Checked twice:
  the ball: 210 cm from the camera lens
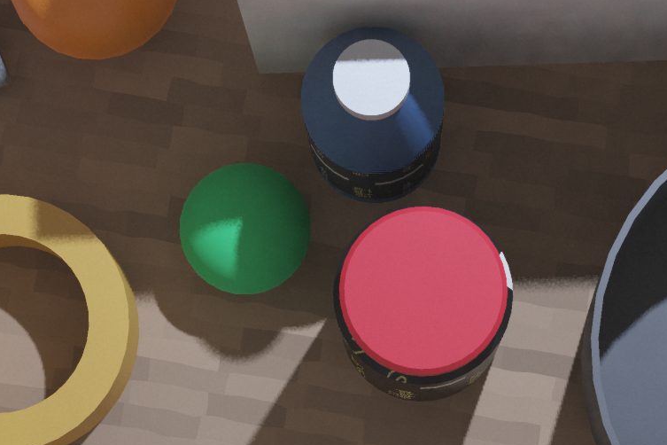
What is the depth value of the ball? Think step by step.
Depth = 210.0 cm, as given
No estimate is needed, so the answer is 210.0 cm.
